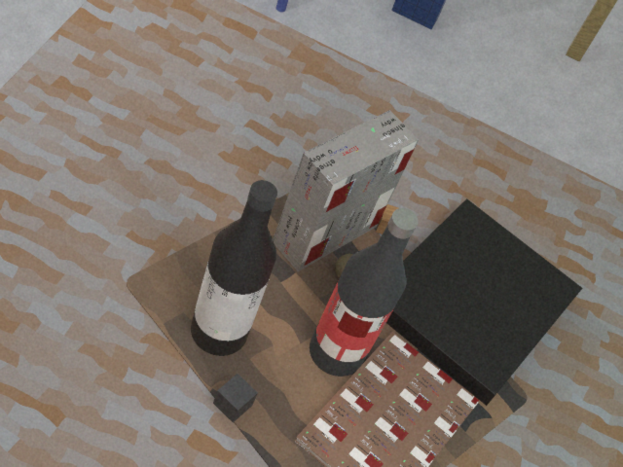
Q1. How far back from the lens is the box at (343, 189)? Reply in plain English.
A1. The camera is separated from the box at (343, 189) by 1299 mm.

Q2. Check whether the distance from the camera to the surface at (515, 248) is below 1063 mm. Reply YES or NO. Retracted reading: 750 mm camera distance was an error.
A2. NO.

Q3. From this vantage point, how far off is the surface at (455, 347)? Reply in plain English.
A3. The scene depth at the surface at (455, 347) is 1367 mm.

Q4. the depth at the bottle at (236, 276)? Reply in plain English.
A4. The distance between the lens and the bottle at (236, 276) is 1169 mm.

